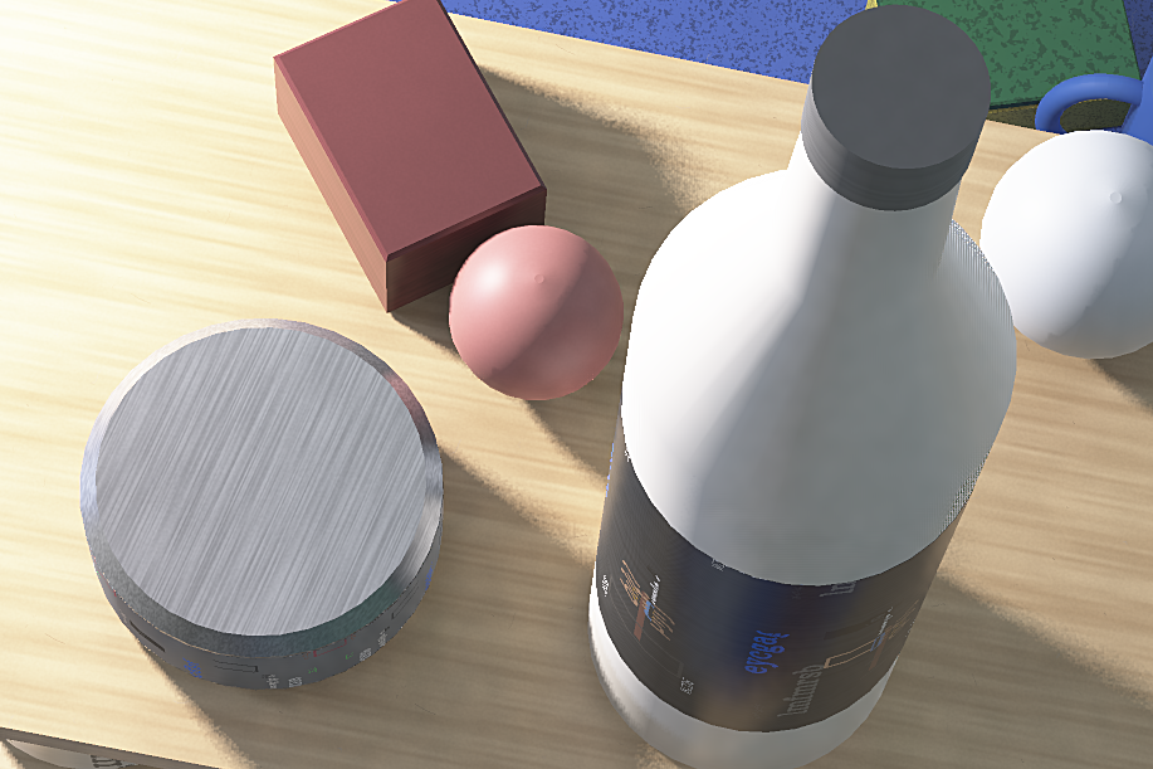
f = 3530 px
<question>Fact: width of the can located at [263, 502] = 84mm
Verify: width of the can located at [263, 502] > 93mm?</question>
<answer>No</answer>
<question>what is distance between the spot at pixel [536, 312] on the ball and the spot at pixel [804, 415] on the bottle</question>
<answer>~199mm</answer>
